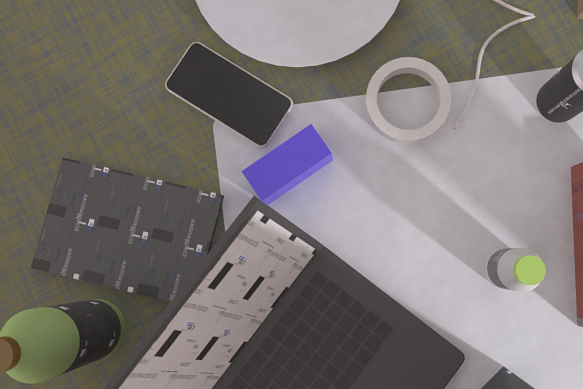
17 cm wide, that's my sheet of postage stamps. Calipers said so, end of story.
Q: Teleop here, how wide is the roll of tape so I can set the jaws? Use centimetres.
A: 10.1 cm
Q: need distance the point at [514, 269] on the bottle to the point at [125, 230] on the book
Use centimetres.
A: 44.7 cm
